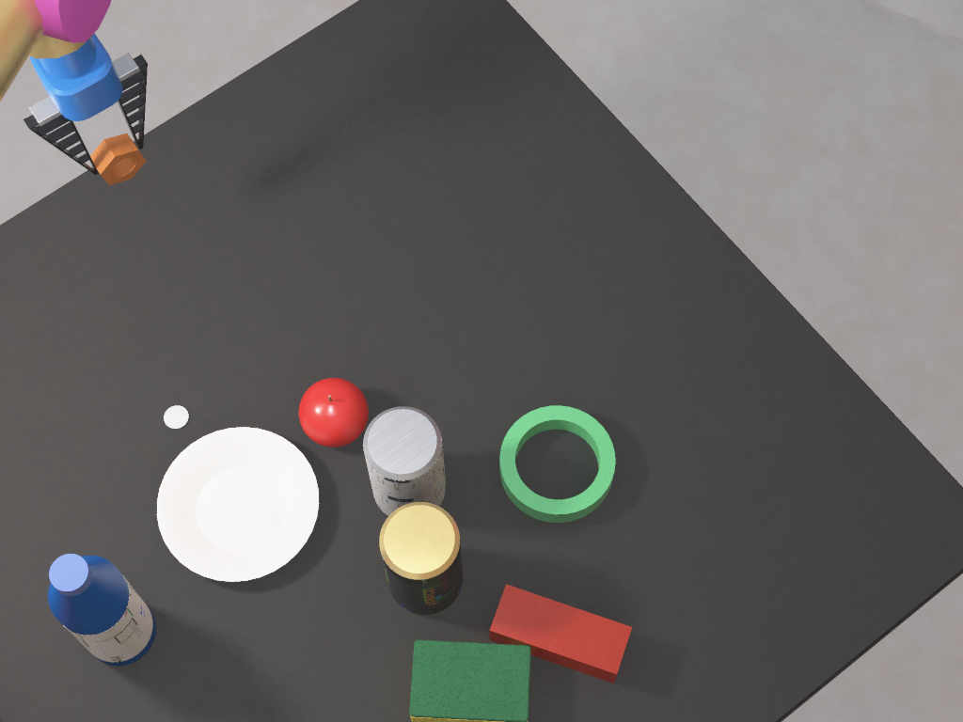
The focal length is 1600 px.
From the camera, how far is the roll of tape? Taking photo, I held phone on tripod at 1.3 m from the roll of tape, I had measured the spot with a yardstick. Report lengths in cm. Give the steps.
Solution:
Depth ≈ 130.0 cm (your figure)
There's nothing to calculate: the depth is 130.0 cm.
